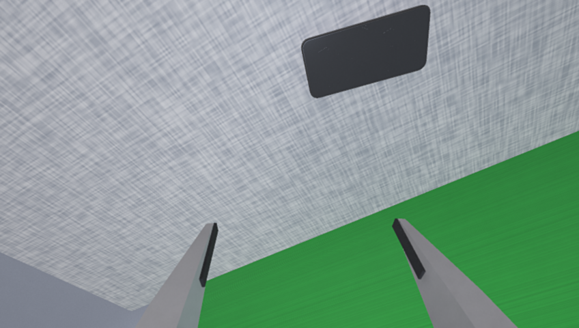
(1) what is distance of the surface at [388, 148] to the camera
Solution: 0.396m
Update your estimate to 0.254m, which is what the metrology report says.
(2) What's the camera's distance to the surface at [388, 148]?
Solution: 0.254m
